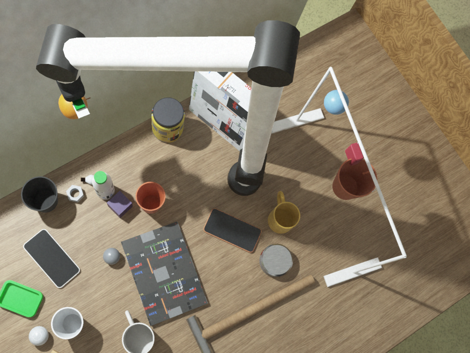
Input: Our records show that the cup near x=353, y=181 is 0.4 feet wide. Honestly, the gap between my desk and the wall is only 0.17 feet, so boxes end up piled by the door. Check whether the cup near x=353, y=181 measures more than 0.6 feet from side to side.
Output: no
